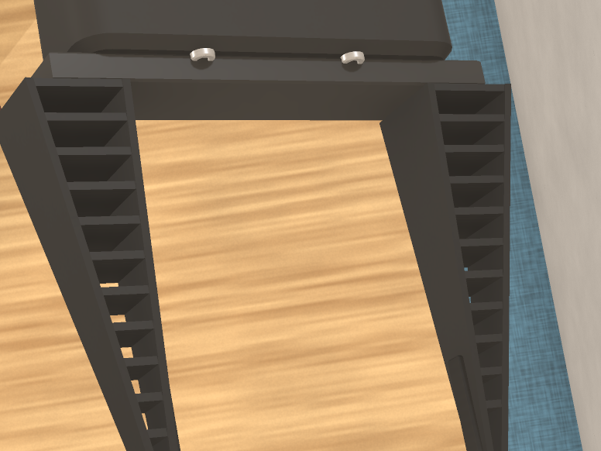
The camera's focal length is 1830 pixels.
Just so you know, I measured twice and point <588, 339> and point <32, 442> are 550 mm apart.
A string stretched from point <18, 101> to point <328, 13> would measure 59 mm.
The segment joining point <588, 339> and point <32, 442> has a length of 550 mm.
